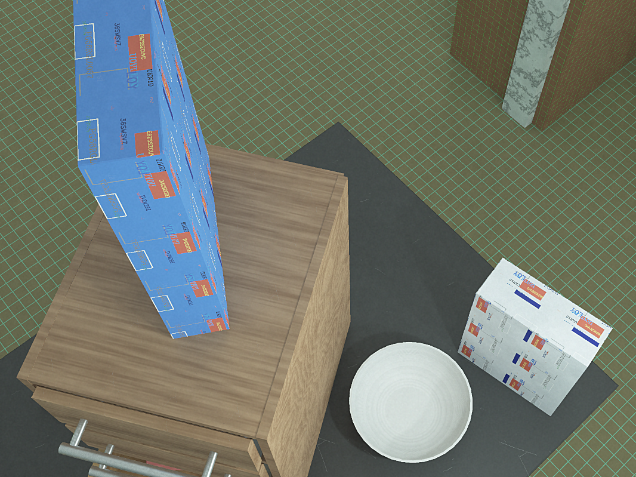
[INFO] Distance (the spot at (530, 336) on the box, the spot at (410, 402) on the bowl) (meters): 0.234
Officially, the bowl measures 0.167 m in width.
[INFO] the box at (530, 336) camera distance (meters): 0.99
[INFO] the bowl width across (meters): 0.167
